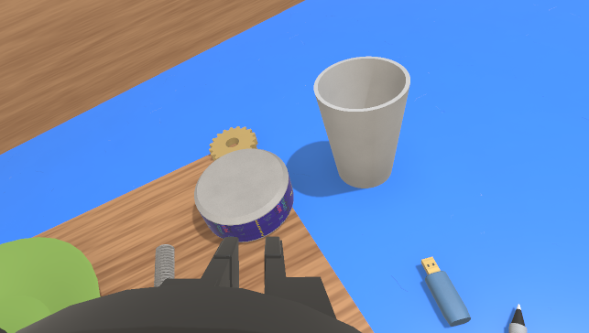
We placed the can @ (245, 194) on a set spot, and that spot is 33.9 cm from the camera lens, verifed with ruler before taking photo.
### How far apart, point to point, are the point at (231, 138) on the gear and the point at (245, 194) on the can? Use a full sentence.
From the point at (231, 138) on the gear to the point at (245, 194) on the can it is 13 cm.

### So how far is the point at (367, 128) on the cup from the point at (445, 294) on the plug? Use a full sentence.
The segment joining the point at (367, 128) on the cup and the point at (445, 294) on the plug has a length of 14 cm.

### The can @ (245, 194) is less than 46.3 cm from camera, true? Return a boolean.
True

